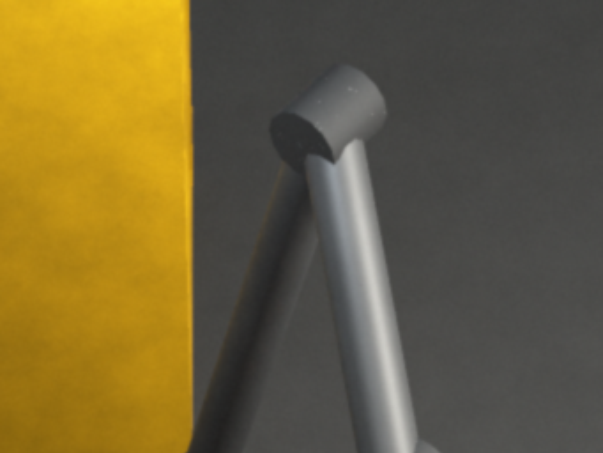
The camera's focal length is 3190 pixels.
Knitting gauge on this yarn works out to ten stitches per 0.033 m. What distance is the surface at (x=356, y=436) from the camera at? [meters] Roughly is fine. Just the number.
2
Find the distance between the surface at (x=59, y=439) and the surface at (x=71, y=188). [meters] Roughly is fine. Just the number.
0.3
